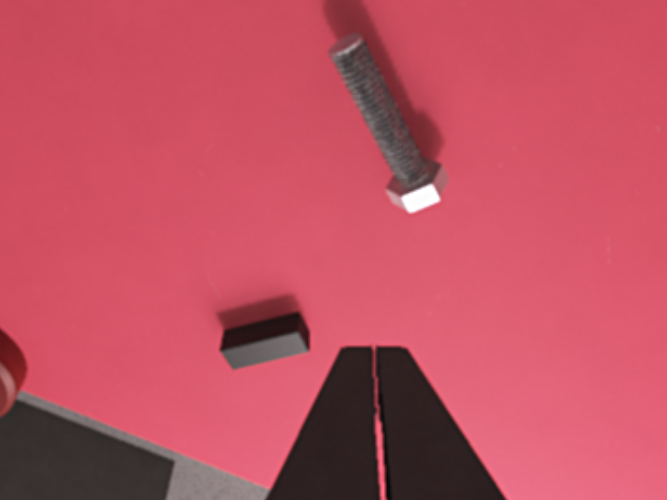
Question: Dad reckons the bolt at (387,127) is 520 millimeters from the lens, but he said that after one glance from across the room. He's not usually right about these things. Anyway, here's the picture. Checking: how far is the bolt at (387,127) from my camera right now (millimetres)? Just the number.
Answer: 240

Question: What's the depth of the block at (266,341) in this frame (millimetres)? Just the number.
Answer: 325

